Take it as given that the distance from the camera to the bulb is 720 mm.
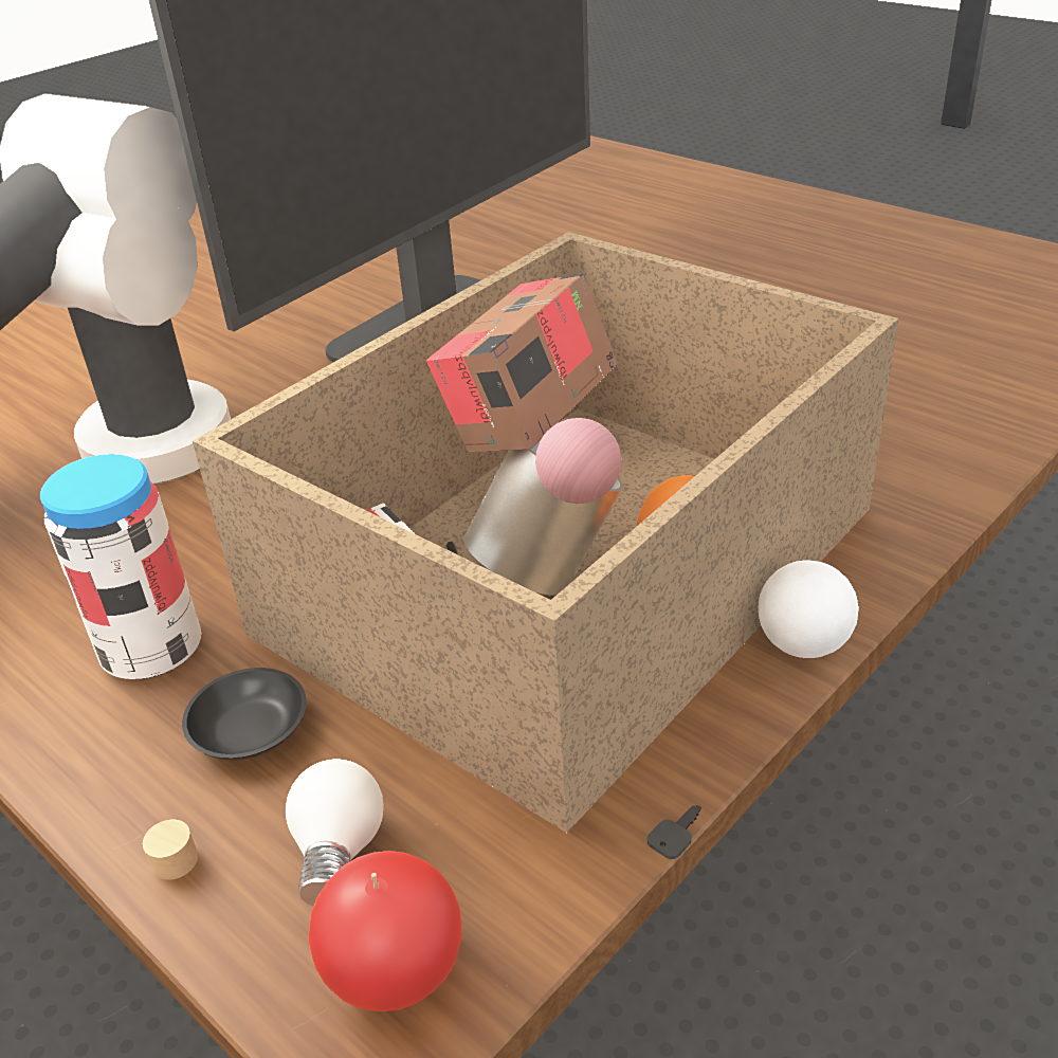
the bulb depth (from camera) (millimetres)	720
